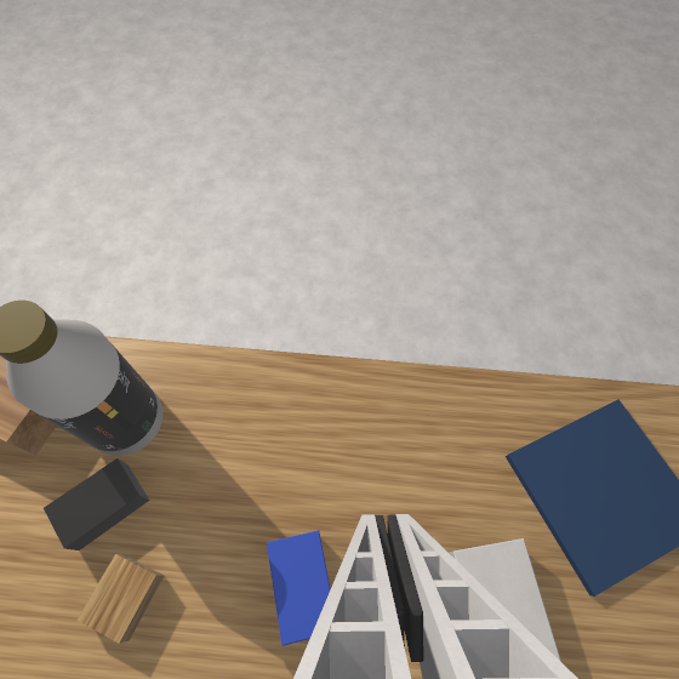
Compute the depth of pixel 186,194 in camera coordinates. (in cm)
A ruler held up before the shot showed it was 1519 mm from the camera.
151.9

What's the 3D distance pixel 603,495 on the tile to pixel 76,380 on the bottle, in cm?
32.1

